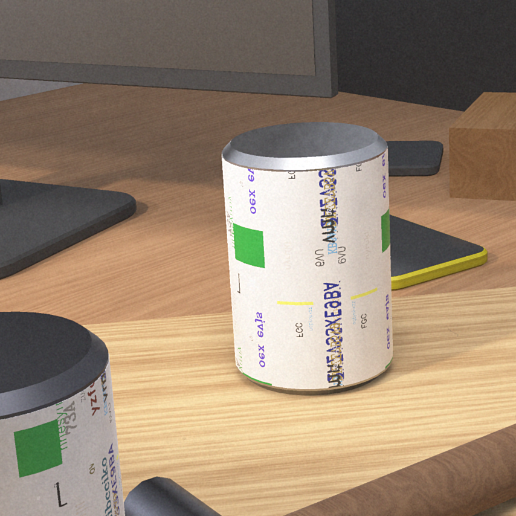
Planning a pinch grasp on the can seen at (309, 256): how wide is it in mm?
About 72 mm.
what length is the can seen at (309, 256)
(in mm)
About 125 mm.
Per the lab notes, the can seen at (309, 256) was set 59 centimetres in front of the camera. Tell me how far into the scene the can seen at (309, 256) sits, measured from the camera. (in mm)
590 mm.
